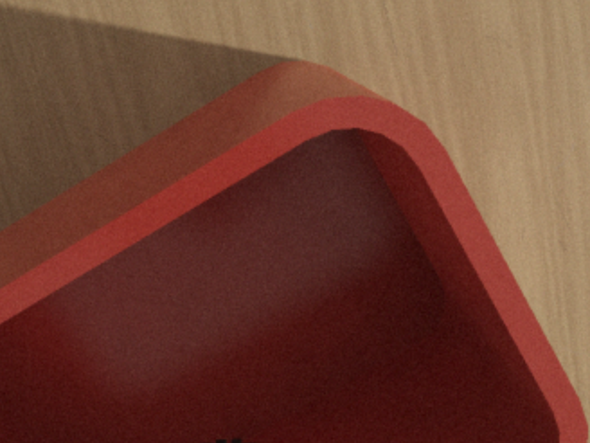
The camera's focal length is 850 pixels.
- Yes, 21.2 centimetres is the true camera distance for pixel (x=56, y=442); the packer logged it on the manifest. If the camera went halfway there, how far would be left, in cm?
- It works out to 10.6 centimetres.
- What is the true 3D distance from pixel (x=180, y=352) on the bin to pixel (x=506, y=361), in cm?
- Straight line: 8.1 centimetres.
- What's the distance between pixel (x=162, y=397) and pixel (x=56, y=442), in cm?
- It comes to 3 centimetres.
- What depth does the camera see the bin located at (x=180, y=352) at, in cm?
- The depth is 20.9 centimetres.
